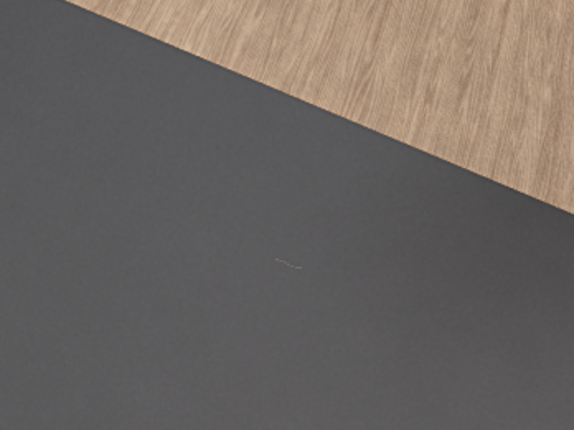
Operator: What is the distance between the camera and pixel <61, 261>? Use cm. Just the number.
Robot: 39.6
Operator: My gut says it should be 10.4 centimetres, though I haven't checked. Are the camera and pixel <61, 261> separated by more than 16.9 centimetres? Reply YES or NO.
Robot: YES
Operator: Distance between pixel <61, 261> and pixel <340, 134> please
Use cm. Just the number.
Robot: 18.4
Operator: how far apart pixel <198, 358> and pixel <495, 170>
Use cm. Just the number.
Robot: 142.4
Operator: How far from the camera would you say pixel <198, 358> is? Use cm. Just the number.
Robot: 39.6
